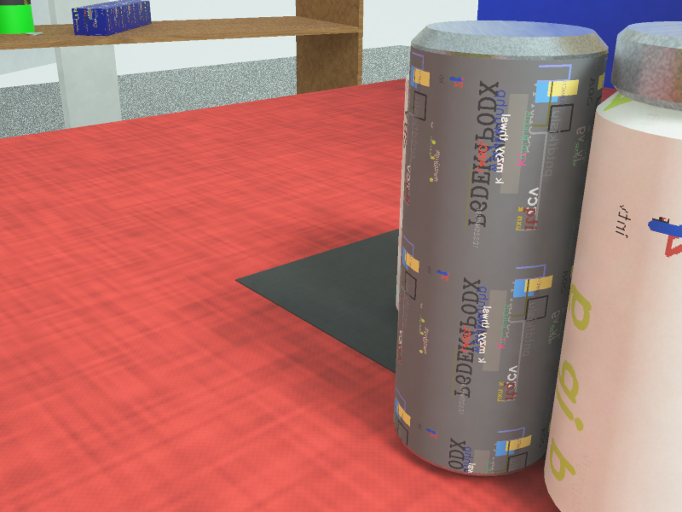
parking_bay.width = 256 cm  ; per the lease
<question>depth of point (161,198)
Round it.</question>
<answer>About 49 cm.</answer>
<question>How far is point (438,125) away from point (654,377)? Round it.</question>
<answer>About 8 cm.</answer>
